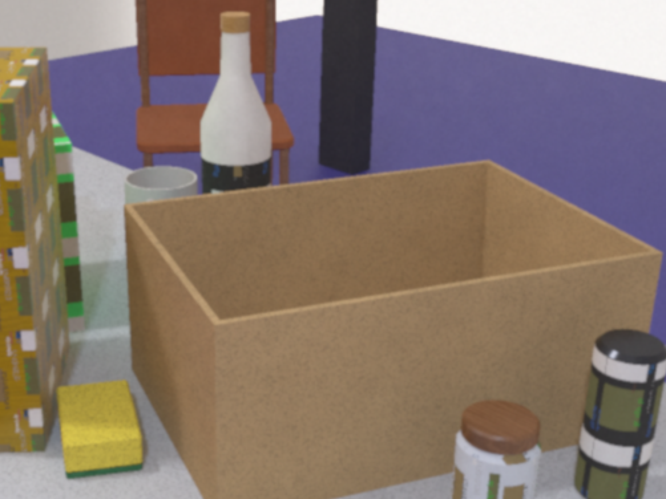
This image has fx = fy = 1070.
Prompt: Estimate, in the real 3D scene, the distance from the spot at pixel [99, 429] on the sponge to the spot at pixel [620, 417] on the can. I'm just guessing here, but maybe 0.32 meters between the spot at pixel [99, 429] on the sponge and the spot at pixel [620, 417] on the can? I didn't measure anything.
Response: 0.406 meters

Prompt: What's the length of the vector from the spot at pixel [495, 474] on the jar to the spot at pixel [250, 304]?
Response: 0.357 meters

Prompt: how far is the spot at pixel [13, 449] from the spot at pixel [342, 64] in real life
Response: 3.279 meters

